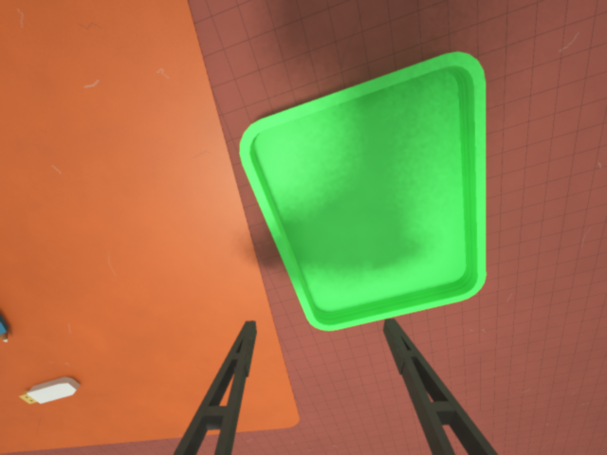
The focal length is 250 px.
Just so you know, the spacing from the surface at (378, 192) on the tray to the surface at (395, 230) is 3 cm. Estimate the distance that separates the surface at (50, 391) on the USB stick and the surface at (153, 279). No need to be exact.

17 cm

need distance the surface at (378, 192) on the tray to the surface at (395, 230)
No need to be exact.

3 cm

